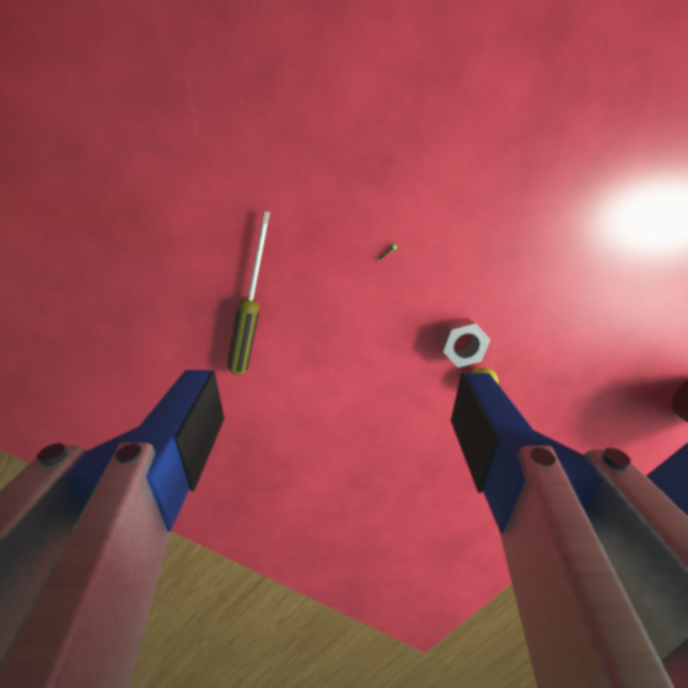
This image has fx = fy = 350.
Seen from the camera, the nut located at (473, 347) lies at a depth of 33.7 centimeters.
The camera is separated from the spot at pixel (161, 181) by 28.4 centimeters.
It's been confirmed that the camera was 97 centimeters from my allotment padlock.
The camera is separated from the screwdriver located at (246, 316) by 30.7 centimeters.
